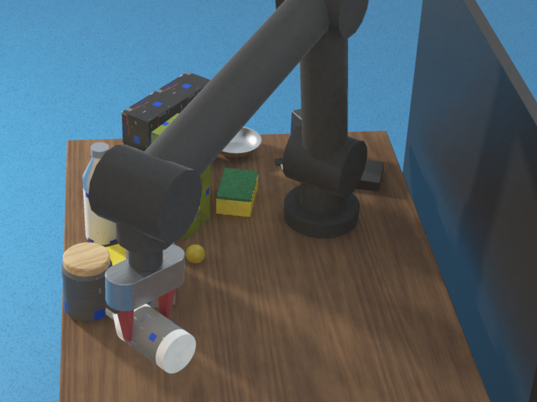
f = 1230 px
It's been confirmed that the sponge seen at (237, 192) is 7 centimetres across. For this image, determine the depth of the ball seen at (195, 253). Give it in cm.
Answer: 213 centimetres
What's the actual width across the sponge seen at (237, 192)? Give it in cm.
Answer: 7 centimetres
